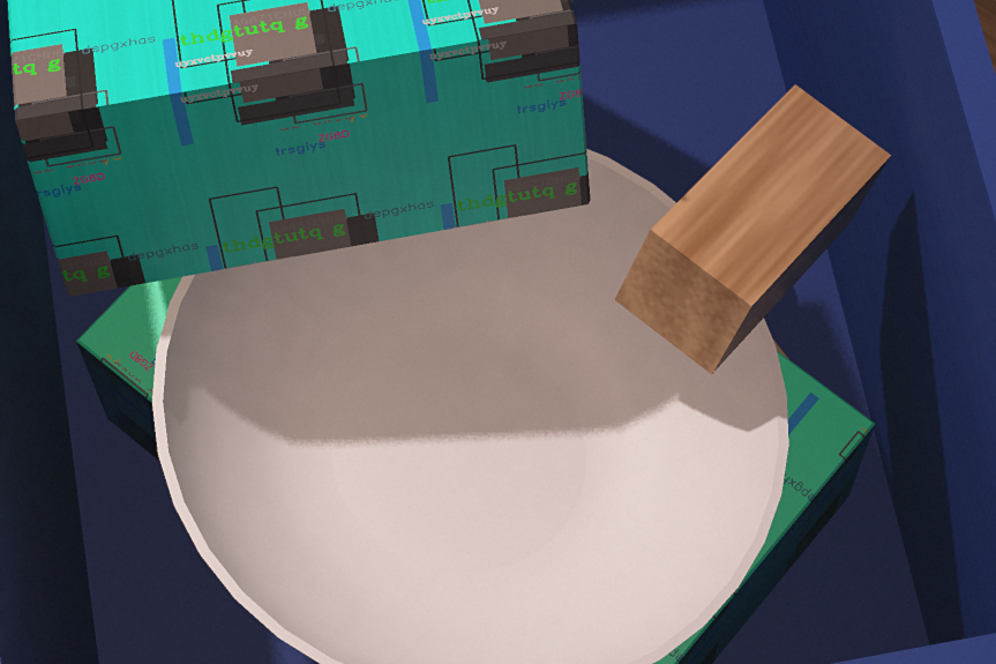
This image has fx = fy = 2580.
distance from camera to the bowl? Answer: 0.782 m.
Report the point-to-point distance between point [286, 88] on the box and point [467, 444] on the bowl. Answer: 0.141 m.
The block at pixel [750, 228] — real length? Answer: 0.088 m.
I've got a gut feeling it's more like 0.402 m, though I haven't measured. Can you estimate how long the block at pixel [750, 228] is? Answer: 0.088 m.
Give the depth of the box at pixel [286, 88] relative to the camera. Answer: 0.696 m.
